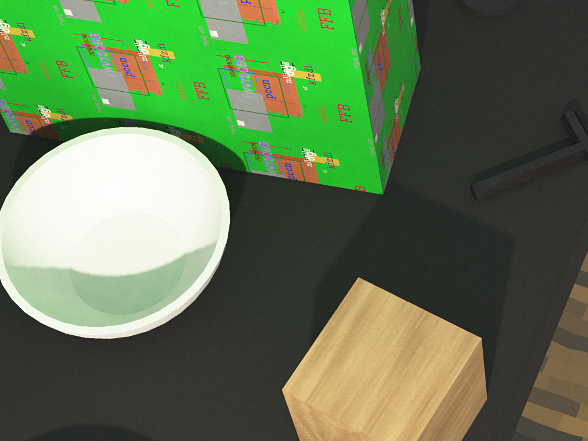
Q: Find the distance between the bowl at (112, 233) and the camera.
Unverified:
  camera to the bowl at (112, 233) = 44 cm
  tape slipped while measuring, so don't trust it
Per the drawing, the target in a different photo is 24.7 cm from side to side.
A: The camera is 59.6 cm from the bowl at (112, 233).
